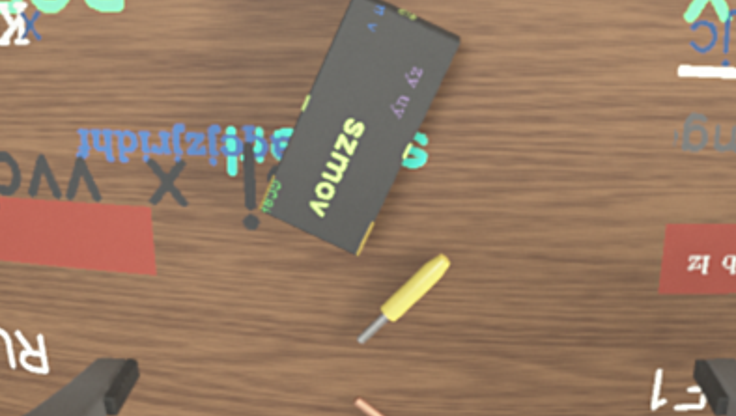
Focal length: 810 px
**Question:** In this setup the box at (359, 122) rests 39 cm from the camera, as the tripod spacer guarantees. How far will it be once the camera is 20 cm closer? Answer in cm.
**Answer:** 19 cm

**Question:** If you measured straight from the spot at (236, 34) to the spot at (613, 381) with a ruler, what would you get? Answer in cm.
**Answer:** 29 cm

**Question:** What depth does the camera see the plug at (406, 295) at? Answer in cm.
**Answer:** 43 cm

